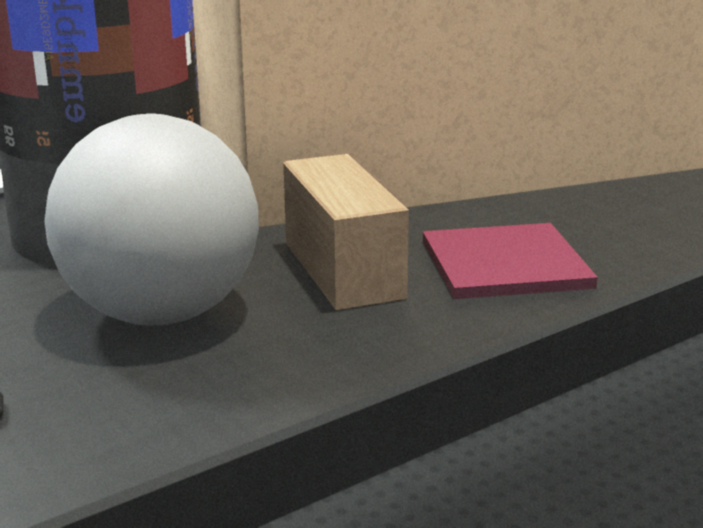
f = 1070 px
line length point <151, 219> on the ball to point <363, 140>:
13.7 cm
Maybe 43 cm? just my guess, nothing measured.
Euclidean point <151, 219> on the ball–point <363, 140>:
13.7 cm
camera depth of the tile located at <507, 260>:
38.1 cm
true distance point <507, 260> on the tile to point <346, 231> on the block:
6.9 cm
